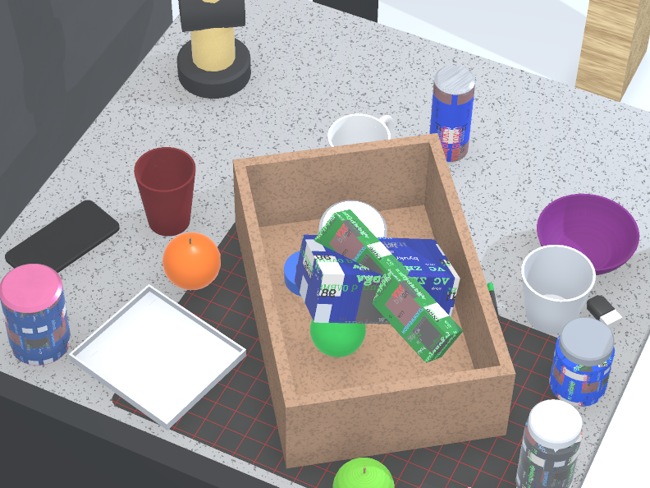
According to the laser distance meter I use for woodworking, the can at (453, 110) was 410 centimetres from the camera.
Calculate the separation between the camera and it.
410 centimetres
